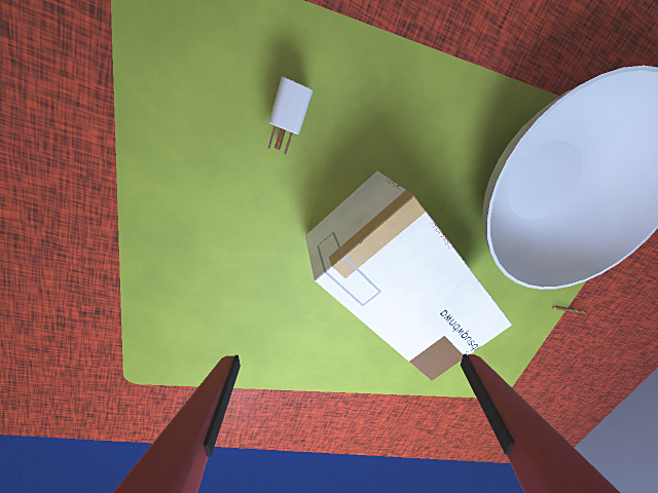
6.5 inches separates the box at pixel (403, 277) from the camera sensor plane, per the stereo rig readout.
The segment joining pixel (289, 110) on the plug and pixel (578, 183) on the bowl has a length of 8.8 inches.
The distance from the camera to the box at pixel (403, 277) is 6.5 inches.
